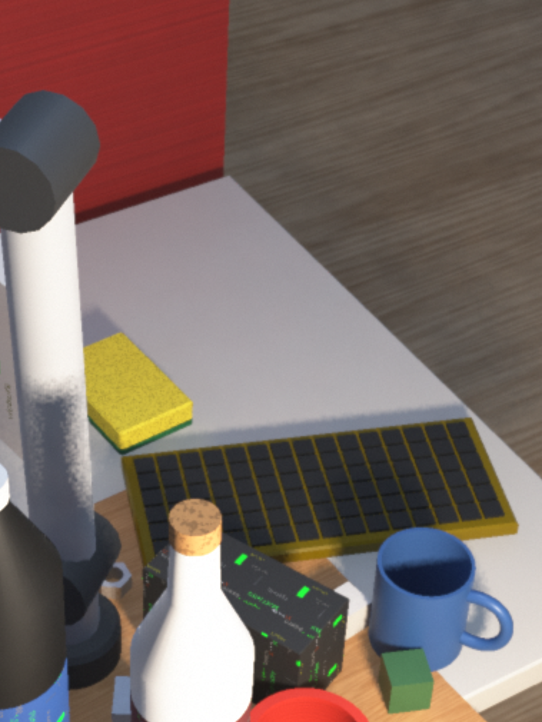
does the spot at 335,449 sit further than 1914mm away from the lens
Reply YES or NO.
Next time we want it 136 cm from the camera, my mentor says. NO.
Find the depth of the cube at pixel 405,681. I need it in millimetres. Relative to the camera, the cube at pixel 405,681 sits at a depth of 1294mm.
